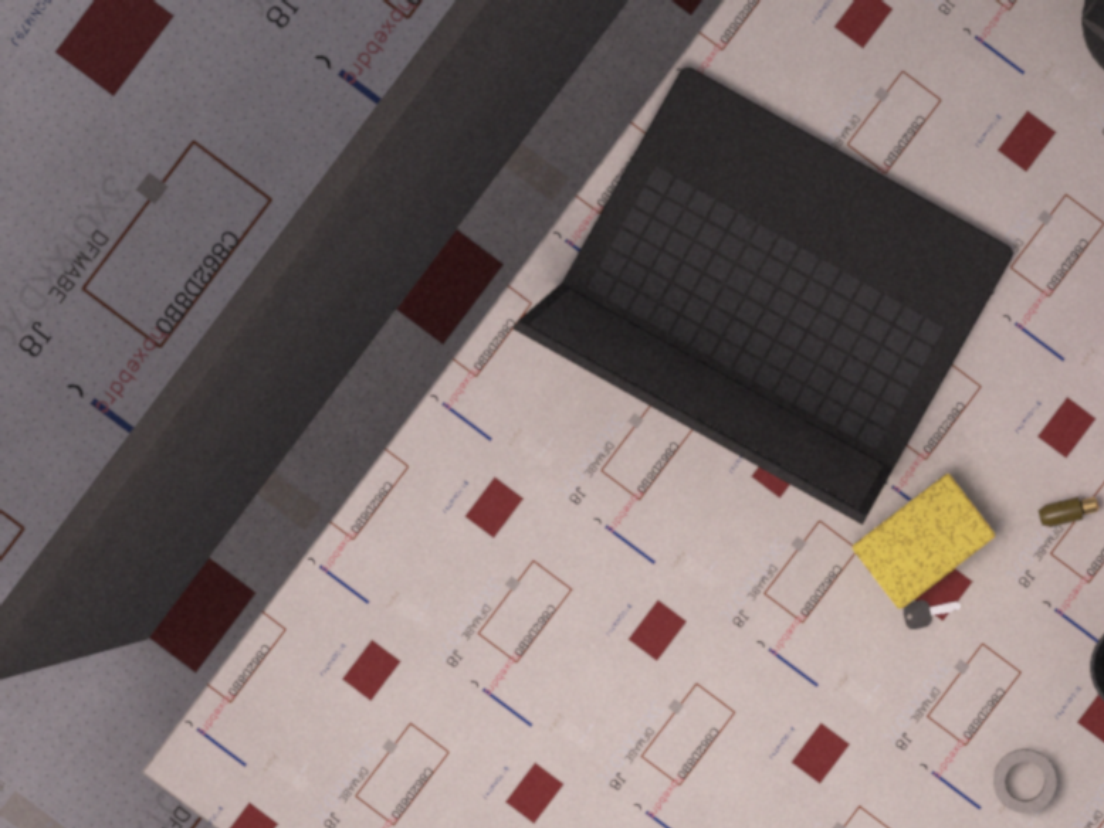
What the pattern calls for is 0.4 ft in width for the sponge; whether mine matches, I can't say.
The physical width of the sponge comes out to 0.2 ft.
